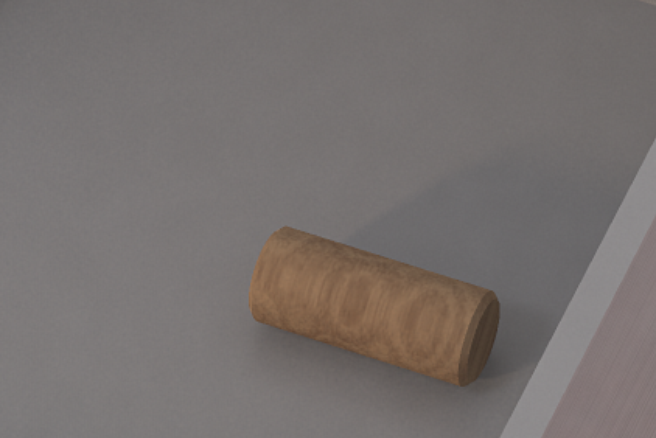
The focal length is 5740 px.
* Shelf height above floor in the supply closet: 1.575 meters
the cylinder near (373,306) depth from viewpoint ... 1.257 meters
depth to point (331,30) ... 1.337 meters
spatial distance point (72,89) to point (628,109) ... 0.128 meters
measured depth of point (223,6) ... 1.343 meters
